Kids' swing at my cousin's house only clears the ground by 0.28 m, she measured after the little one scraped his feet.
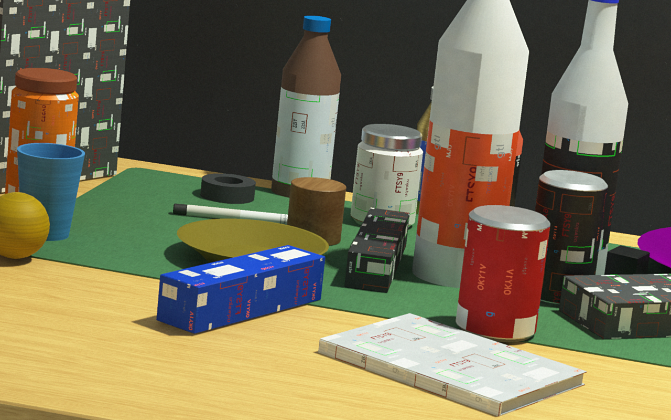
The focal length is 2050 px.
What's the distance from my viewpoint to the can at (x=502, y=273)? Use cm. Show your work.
Physical span ≈ 12.4 cm
Endpoints: (494, 341), (511, 206)
Span in the image = √((511 - 494)² + (341 - 206)²) = 136 px
Depth = focal length × physical span / span in the image = 2050 × 12.4 / 136 = 186.9 cm
